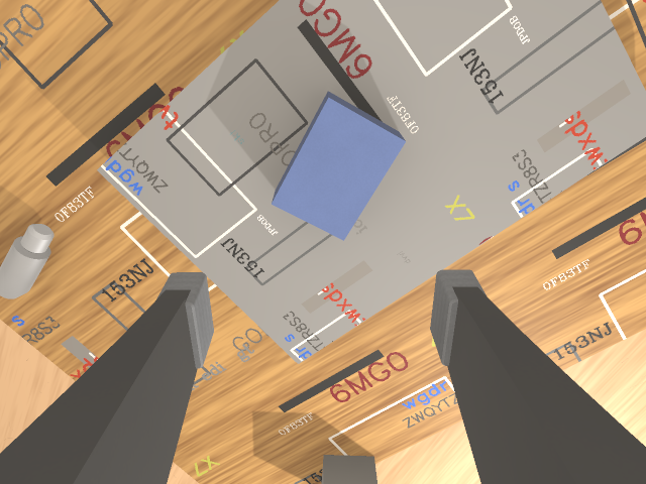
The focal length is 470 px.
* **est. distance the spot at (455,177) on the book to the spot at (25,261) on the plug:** 234 mm
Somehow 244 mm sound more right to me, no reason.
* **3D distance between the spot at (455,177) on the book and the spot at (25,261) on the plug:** 234 mm
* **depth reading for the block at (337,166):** 213 mm
